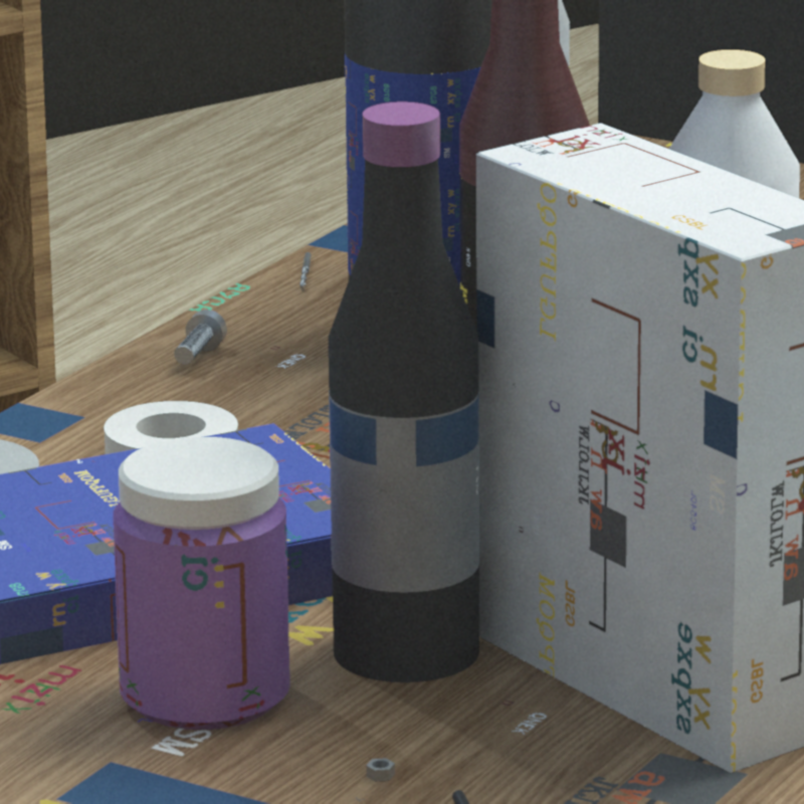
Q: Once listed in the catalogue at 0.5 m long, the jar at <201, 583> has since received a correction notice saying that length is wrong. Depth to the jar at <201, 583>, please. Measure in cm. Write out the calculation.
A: Actual size ≈ 11.5 cm
Opposite edges: (197, 437), (206, 728)
Size in pixels = √((206 − 197)² + (728 − 437)²) = 291 px
Focal length ≈ 4200 px
Depth = focal length × actual size ÷ size in pixels = 4200 × 11.5 ÷ 291 = 166.0 cm
